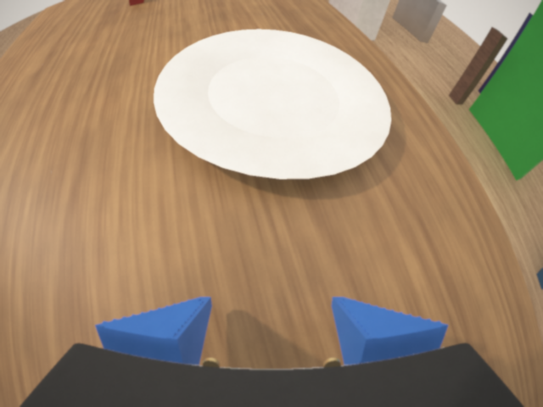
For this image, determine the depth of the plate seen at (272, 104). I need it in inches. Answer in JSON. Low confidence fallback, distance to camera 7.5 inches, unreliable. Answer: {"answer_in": 7.7}
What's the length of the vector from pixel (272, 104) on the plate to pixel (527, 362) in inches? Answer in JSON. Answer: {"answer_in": 11.7}
